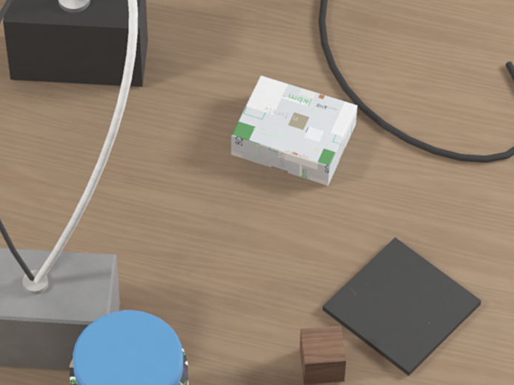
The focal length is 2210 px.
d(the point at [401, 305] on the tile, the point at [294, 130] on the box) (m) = 0.18
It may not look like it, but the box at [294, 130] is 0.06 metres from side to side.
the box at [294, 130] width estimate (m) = 0.06
